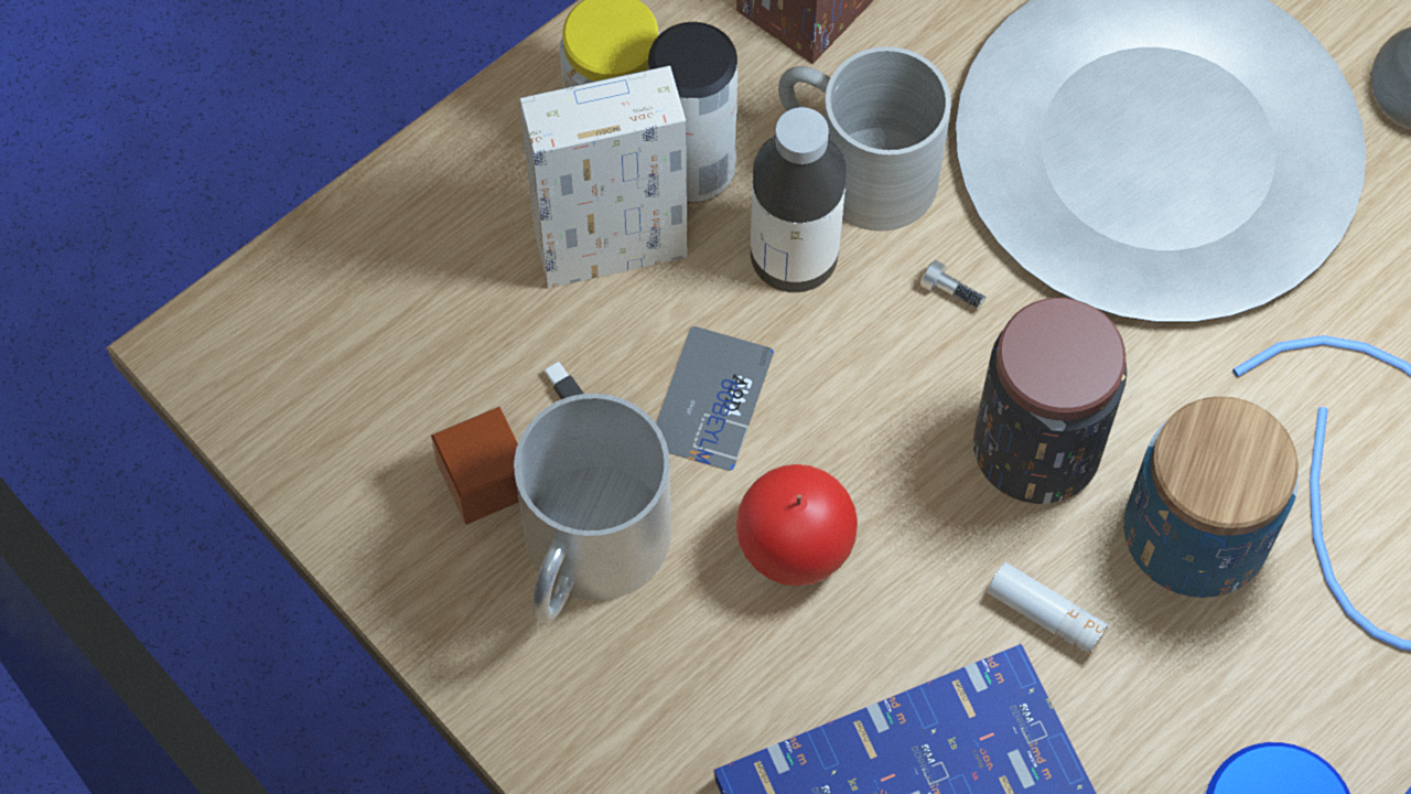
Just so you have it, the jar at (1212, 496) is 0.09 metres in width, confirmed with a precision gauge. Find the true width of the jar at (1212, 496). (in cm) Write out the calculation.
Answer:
Physical size = 9.0 cm, as given
So the width is 9.0 cm.
